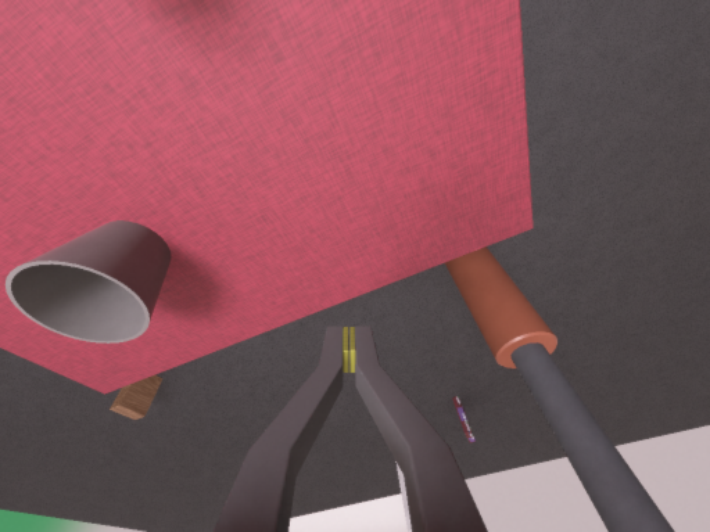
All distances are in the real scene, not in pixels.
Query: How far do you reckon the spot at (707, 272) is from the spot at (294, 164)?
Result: Roughly 218.7 cm
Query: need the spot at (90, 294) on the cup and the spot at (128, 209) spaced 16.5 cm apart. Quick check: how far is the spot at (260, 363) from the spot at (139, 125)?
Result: Roughly 158.7 cm
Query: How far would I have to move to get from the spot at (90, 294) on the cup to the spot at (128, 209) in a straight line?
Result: Roughly 8.6 cm
